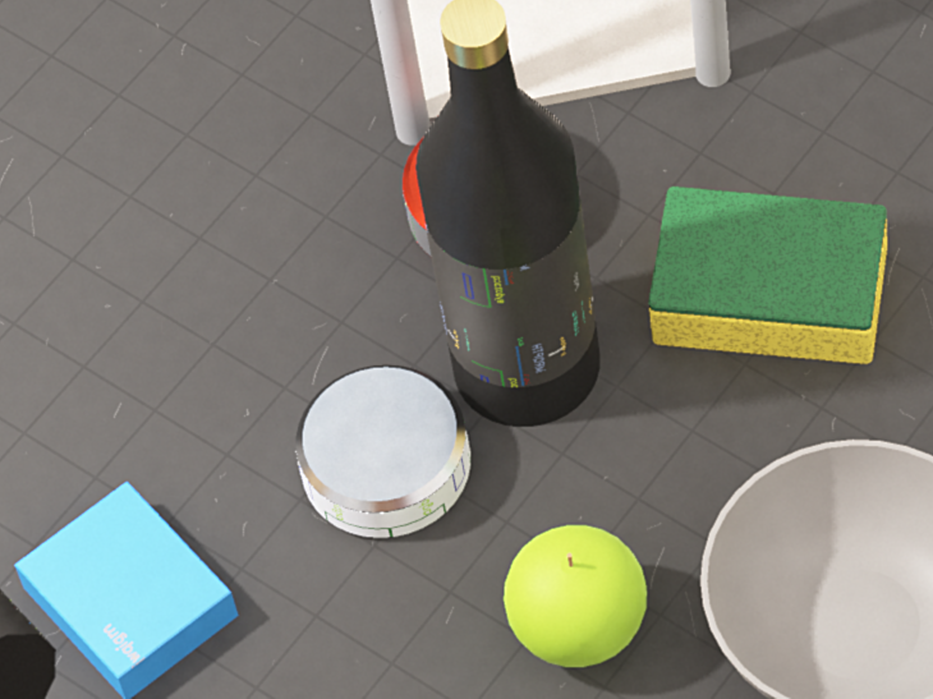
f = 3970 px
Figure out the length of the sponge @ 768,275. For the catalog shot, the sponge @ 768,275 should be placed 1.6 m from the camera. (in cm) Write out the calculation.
Depth: about 202.5 cm
Endpoints: (656, 264), (881, 285)
Span in pixels = sqrt((881 - 656)^2 + (285 - 264)^2) = 226 px
Actual span = depth * span in pixels / focal length = 202.5 * 226 / 3970 = 11.5 cm
